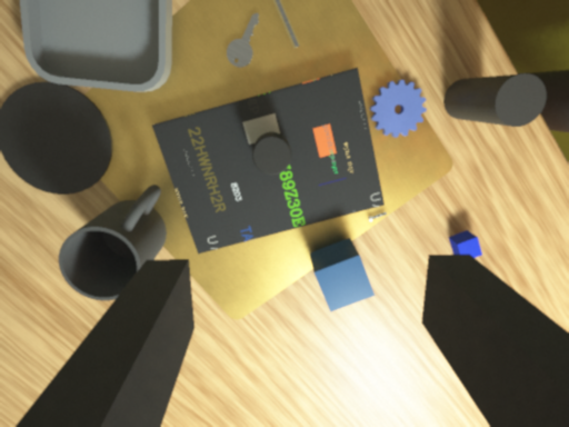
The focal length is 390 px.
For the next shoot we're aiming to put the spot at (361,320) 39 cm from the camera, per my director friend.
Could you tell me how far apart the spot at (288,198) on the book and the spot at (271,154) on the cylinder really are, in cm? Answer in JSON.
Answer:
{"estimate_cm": 6.1}
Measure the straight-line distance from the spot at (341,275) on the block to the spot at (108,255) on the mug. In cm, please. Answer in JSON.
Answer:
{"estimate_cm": 23.2}
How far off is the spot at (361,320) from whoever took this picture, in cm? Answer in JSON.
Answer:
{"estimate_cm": 43.8}
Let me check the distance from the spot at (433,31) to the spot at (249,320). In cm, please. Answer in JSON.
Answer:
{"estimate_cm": 34.4}
